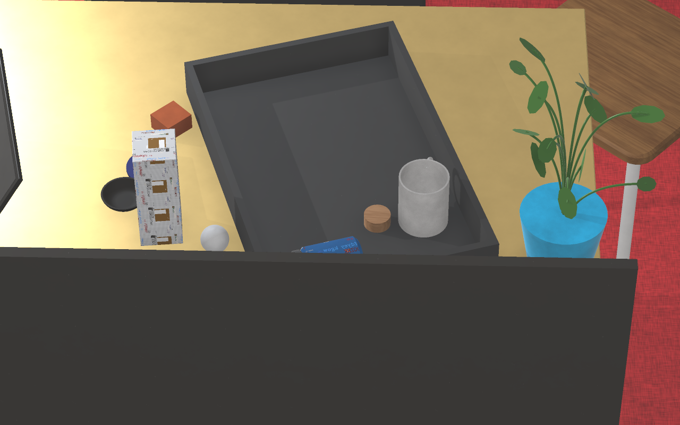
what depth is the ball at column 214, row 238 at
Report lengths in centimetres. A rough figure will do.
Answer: 398
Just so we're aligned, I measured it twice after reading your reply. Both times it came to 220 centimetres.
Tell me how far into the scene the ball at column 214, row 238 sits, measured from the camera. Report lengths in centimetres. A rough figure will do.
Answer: 220
